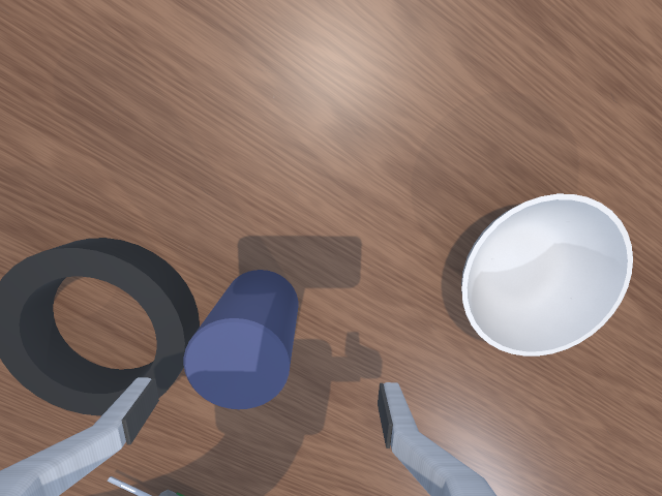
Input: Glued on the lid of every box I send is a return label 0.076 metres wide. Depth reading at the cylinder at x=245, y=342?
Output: Roughly 0.141 metres.
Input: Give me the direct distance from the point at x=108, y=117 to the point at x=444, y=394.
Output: 0.278 metres or so.
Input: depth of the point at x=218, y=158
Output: 0.185 metres from the camera.
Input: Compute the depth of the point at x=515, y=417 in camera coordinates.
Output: 0.241 metres, roughly.
